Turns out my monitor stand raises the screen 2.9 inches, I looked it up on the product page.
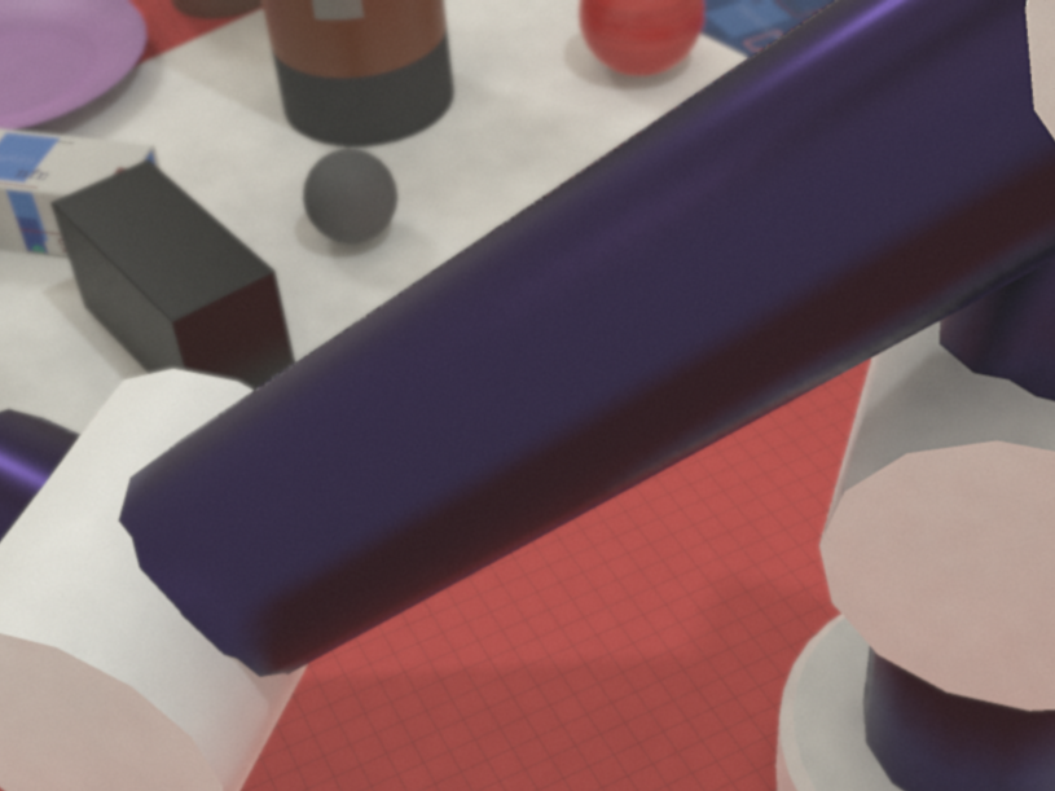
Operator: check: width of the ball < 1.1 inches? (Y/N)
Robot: N.
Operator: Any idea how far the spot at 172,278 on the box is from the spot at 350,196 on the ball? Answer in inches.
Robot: Just about 4.2 inches.
